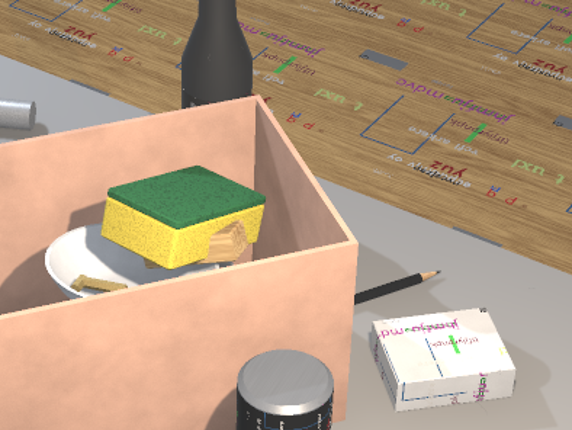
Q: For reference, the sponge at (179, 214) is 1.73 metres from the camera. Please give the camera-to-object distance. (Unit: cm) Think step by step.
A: Depth ≈ 173.0 cm (as stated)
Answer: 173.0 cm
